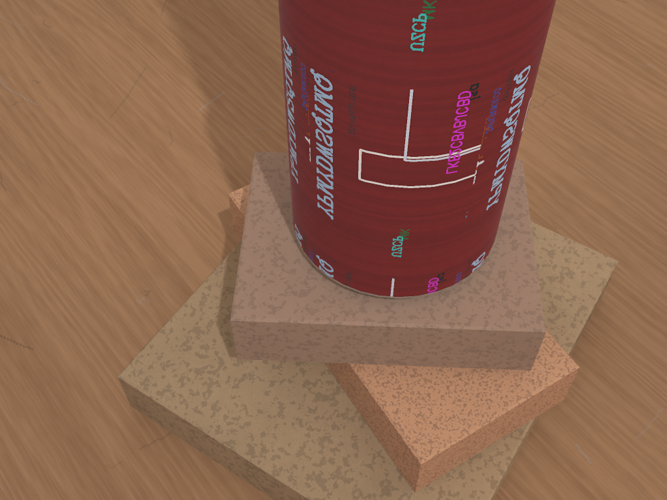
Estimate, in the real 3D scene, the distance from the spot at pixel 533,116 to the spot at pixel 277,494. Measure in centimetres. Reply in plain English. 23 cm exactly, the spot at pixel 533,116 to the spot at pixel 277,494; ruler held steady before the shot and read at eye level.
It comes to 23 cm.
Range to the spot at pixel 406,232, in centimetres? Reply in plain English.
The camera is 21.3 cm from the spot at pixel 406,232.
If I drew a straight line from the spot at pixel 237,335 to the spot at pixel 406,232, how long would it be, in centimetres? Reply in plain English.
Straight line: 6.7 cm.
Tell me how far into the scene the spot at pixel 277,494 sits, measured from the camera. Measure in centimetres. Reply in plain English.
27.3 cm from the camera.
